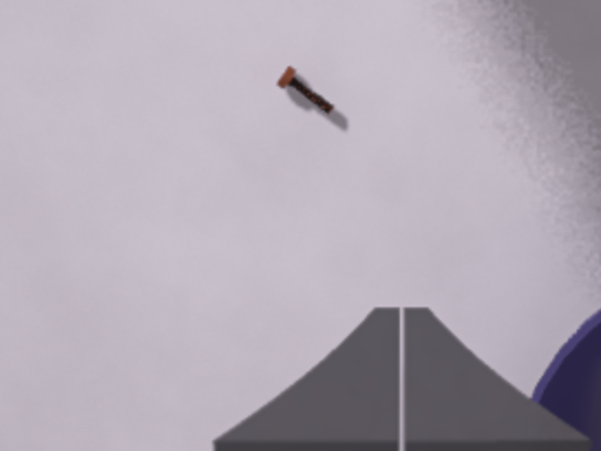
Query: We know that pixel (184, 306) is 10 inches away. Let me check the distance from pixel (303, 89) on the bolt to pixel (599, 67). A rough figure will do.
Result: 3 inches
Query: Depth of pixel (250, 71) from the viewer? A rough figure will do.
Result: Depth: 9 inches.
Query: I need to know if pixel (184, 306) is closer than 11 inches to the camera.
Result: yes
